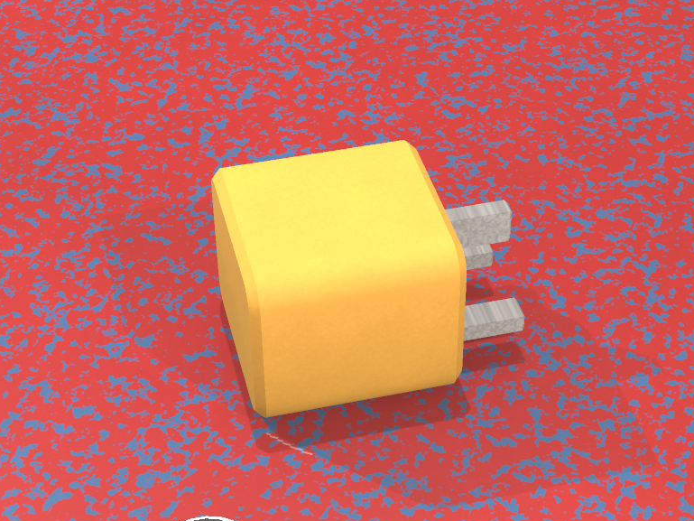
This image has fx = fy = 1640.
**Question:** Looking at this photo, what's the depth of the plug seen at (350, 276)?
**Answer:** That's 31.8 cm.

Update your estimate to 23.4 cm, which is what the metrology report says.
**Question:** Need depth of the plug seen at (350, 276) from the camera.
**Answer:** I'll go with the given 23.4 cm.

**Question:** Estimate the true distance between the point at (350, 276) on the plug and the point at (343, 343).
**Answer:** It comes to 1.1 cm.

